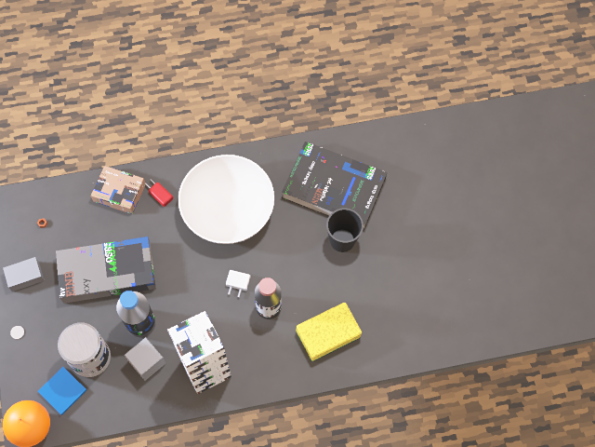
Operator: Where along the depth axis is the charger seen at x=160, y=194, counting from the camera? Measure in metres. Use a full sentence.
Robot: The range from the camera to the charger seen at x=160, y=194 is 1.84 m.
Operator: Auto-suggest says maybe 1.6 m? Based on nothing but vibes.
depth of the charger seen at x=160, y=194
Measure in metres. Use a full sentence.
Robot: The range from the camera to the charger seen at x=160, y=194 is 1.84 m.
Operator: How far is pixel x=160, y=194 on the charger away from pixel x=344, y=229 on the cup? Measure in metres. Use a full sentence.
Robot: Going straight from pixel x=160, y=194 on the charger to pixel x=344, y=229 on the cup covers 0.36 m.
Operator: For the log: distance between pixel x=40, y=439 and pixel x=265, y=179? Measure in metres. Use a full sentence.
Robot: Between pixel x=40, y=439 and pixel x=265, y=179, the distance is 0.63 m.
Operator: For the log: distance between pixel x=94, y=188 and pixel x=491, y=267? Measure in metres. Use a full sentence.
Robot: Measured point to point, pixel x=94, y=188 and pixel x=491, y=267 are 0.78 m apart.
